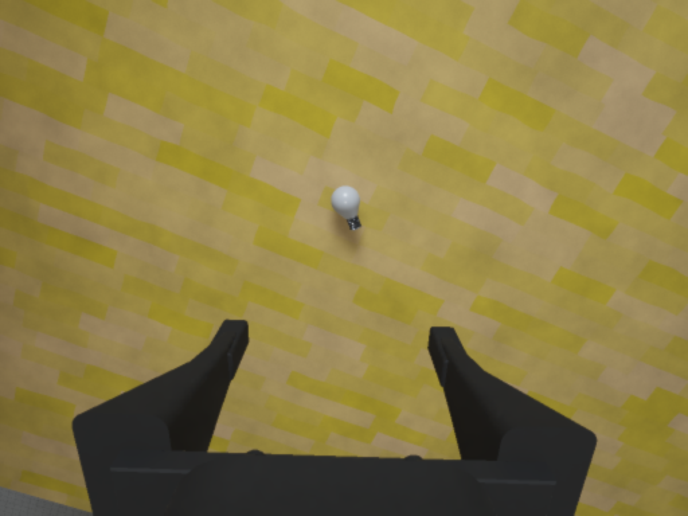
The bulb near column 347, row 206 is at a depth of 0.35 meters.
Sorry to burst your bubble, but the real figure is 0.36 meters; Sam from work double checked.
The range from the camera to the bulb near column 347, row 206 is 0.36 meters.
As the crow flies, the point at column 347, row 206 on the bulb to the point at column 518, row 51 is 0.2 meters.
